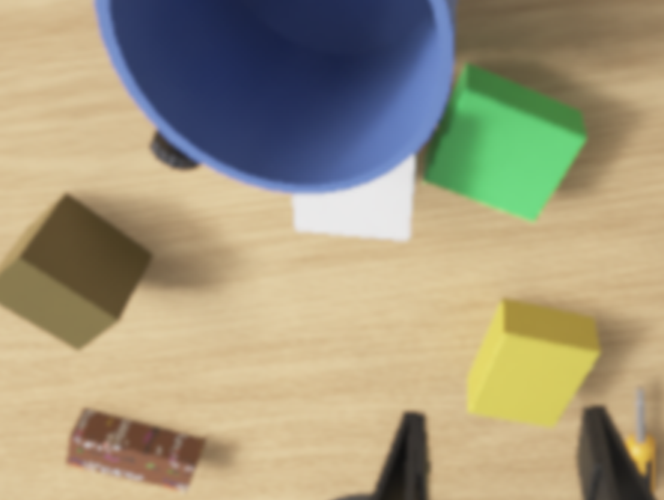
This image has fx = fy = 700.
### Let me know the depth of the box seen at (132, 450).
Seen from the camera, the box seen at (132, 450) lies at a depth of 40.8 cm.

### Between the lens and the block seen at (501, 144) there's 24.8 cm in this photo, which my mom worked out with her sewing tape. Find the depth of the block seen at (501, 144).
Measured from the camera, the block seen at (501, 144) is 24.8 cm away.

